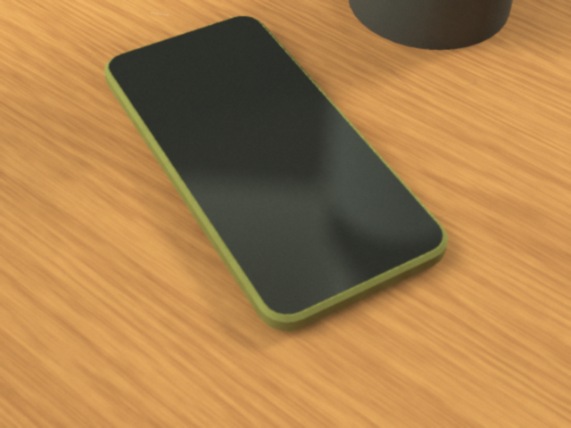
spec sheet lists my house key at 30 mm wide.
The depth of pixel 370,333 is 292 mm.
